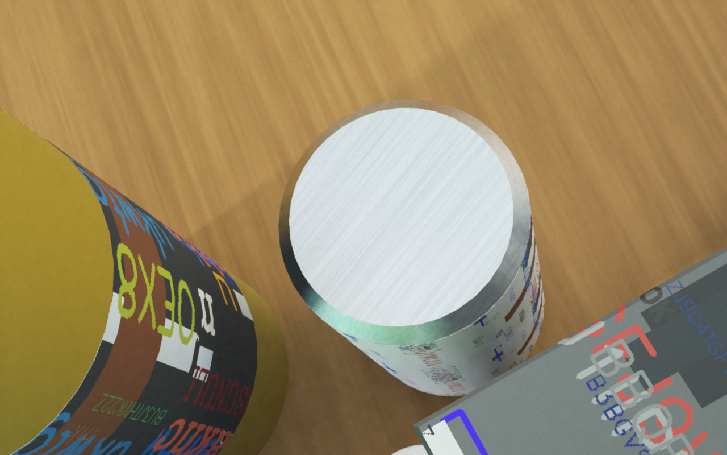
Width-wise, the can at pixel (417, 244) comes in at 2.5 inches.
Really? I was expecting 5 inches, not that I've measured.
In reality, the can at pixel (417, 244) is 2.5 inches wide.
